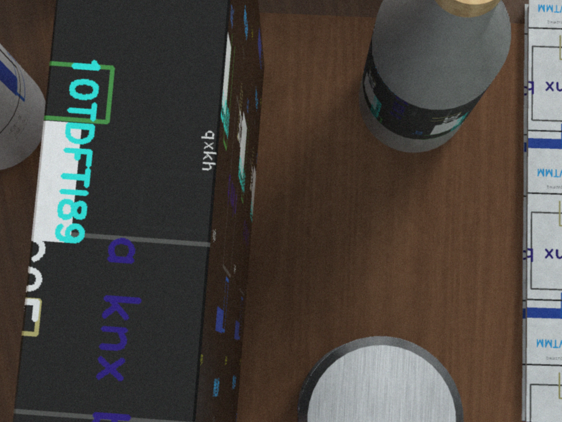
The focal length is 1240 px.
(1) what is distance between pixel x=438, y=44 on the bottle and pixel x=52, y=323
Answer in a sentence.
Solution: The Euclidean distance from pixel x=438, y=44 on the bottle to pixel x=52, y=323 measures 21.2 centimeters.
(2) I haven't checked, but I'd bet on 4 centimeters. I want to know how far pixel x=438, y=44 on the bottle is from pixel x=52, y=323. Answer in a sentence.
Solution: The direct distance between pixel x=438, y=44 on the bottle and pixel x=52, y=323 works out to 21.2 centimeters.
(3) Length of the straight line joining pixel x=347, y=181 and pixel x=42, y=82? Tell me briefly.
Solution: Straight-line distance, pixel x=347, y=181 to pixel x=42, y=82: 17.7 centimeters.
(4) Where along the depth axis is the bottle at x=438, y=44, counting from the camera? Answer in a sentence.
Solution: Measured from the camera, the bottle at x=438, y=44 is 50.4 centimeters away.
